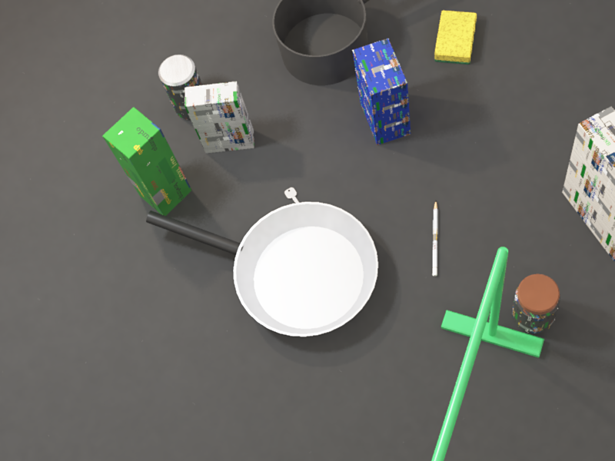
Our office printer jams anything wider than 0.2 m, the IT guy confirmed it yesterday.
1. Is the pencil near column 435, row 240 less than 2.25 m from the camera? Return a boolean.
True
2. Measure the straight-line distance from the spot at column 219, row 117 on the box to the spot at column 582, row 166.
0.61 m
